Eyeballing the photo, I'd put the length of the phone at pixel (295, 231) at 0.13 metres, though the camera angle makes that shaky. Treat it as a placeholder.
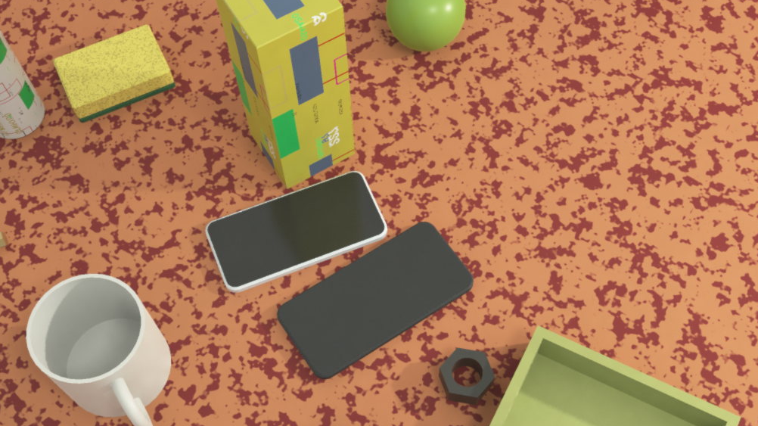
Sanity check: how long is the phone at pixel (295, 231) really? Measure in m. ~0.145 metres.
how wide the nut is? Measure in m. ~0.043 metres.
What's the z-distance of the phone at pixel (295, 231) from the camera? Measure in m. ~0.8 metres.
